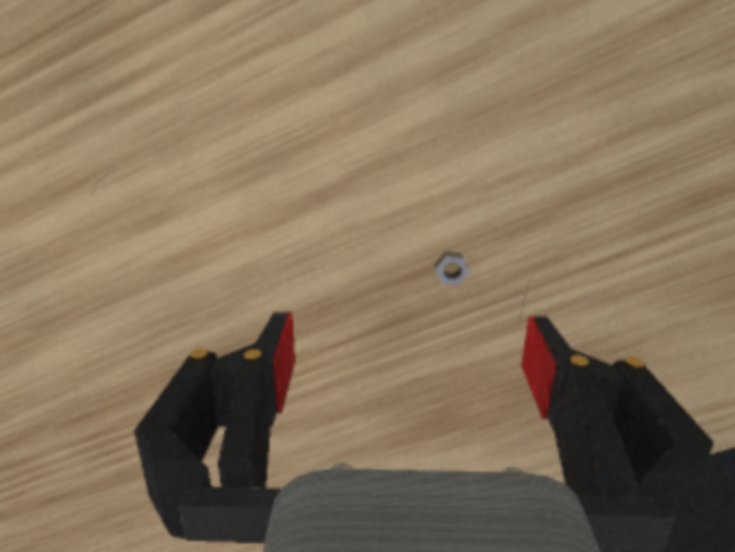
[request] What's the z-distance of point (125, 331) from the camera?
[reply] 25.5 centimeters
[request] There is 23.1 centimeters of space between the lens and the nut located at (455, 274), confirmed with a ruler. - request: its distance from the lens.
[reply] 23.1 centimeters
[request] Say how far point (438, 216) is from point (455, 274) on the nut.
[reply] 2.8 centimeters
